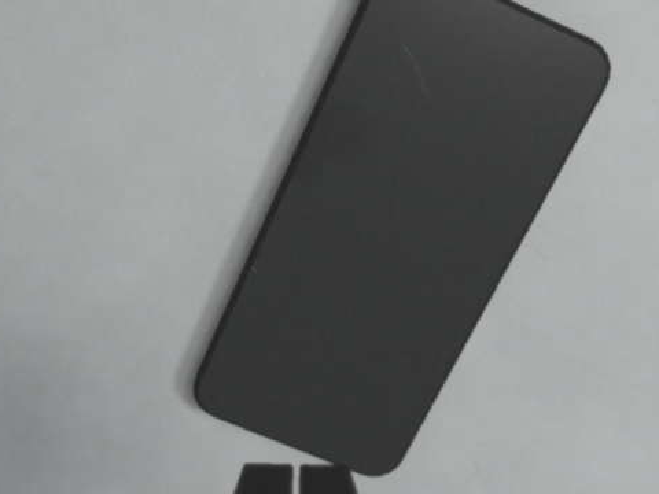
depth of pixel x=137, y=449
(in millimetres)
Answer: 258
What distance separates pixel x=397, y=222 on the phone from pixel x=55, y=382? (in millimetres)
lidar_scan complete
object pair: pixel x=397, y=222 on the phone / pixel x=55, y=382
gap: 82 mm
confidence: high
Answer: 82
